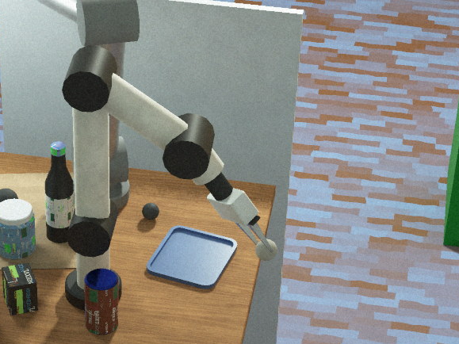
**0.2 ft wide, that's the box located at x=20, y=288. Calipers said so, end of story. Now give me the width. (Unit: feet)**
0.2 ft

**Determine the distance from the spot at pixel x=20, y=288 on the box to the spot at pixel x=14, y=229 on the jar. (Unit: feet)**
approx. 0.5 ft

